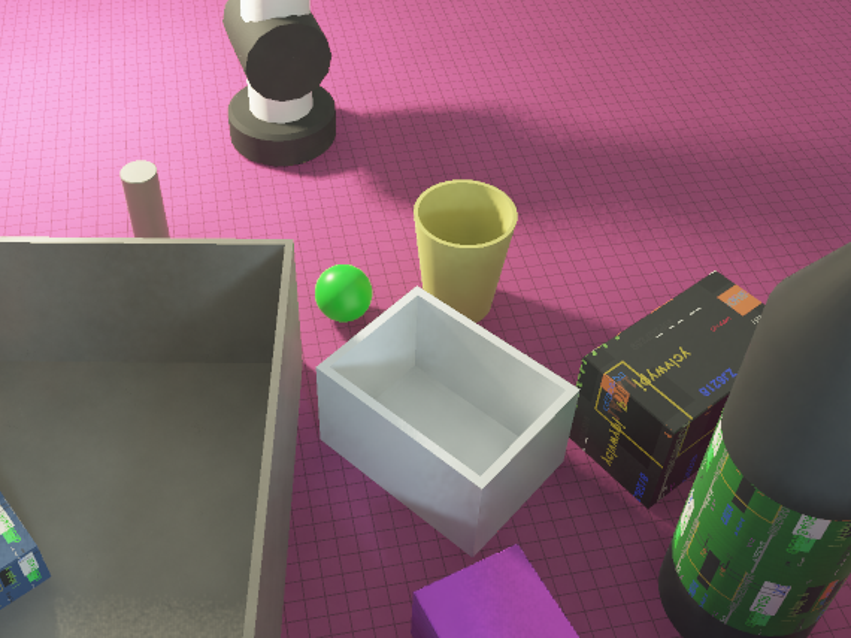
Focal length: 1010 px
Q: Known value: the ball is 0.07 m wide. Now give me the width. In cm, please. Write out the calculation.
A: Real size = 7.0 cm, as given
No estimate is needed, so the answer is 7.0 cm.
